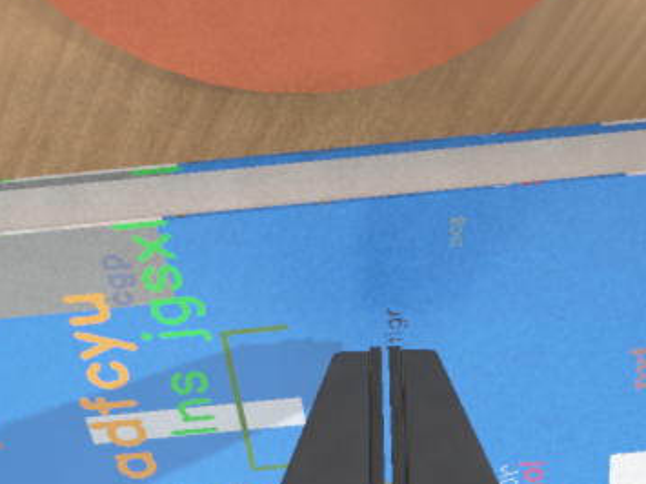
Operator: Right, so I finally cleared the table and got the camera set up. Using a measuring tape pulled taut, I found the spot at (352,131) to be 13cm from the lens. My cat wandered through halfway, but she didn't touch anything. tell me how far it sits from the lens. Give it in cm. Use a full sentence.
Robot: The distance between the lens and the spot at (352,131) is 13 centimeters.
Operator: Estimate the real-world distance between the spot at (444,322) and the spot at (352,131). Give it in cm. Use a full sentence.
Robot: Going straight from the spot at (444,322) to the spot at (352,131) covers 2.8 centimeters.
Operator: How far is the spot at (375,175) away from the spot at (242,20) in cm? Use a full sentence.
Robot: In the real scene, the spot at (375,175) and the spot at (242,20) are separated by 2.6 centimeters, point to point.
